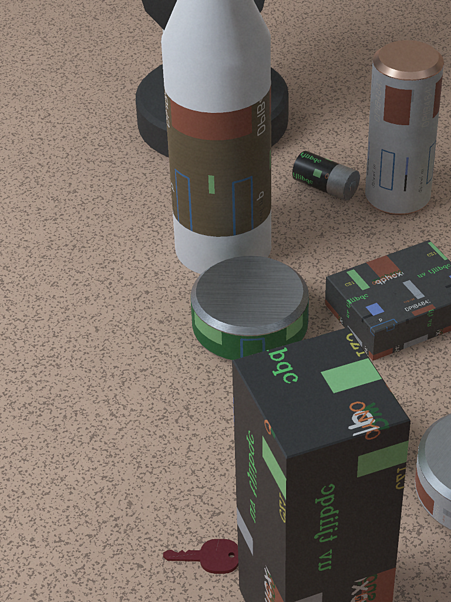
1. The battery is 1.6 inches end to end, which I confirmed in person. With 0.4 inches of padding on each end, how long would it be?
2.4 inches
